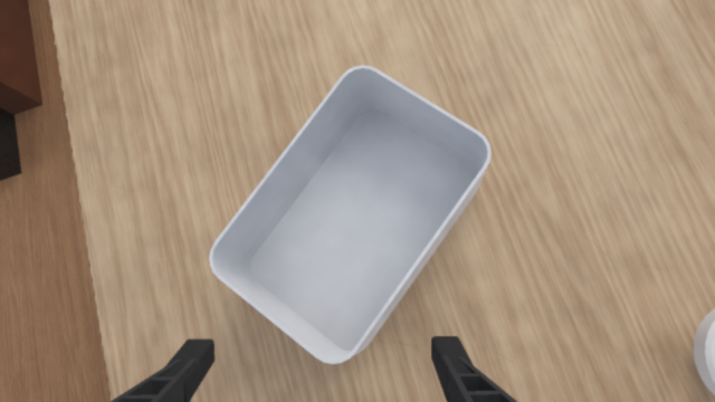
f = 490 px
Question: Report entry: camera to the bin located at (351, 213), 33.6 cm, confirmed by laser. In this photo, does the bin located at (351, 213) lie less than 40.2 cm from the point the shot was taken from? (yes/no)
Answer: yes

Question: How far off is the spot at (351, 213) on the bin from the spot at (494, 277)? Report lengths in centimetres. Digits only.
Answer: 10.3

